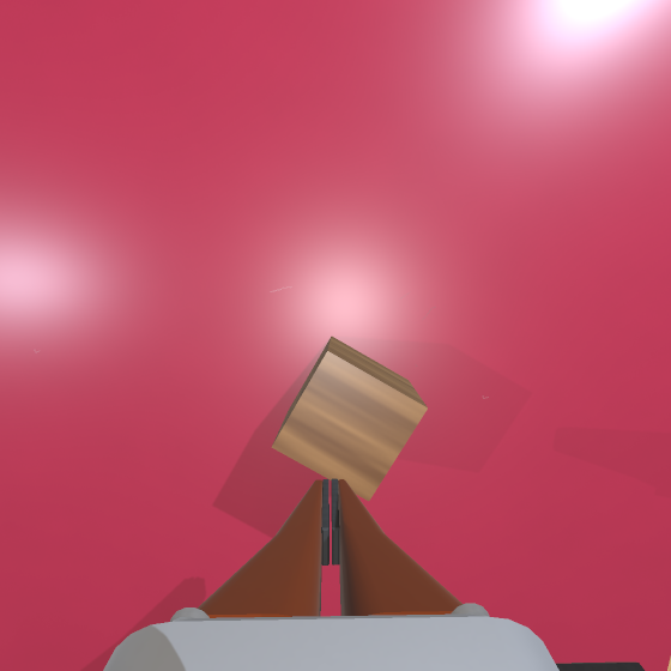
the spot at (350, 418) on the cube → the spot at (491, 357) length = 3.1 in
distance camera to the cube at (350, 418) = 5.3 in
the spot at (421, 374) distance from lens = 6.9 in
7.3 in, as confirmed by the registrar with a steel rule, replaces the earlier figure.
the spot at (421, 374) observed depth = 7.3 in
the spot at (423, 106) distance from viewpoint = 6.7 in
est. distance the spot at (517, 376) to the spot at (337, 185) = 4.9 in
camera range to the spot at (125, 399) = 7.5 in
